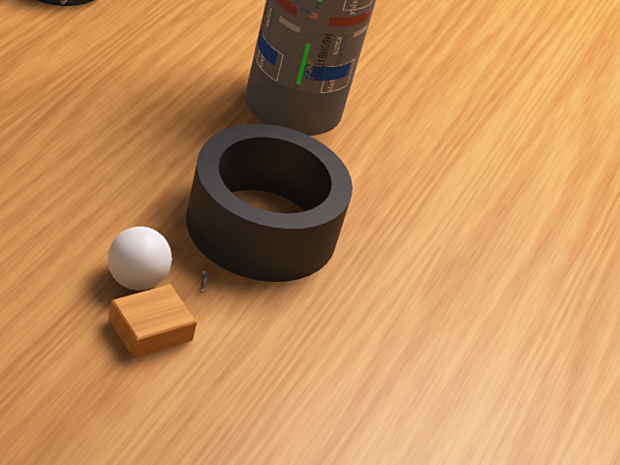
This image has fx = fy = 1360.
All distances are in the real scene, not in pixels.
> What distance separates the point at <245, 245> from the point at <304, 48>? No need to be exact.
17 cm
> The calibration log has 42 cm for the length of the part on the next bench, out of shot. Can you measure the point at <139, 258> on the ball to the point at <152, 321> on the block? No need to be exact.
4 cm
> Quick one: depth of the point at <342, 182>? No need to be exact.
90 cm
